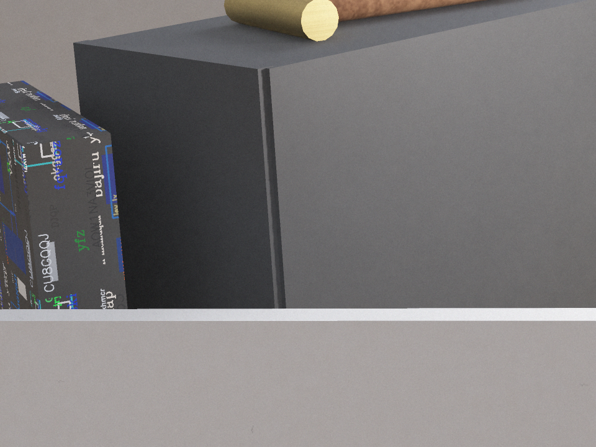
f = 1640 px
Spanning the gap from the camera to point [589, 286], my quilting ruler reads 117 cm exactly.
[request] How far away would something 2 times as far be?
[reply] It works out to 234 cm.
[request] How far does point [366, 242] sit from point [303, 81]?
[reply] It comes to 12 cm.
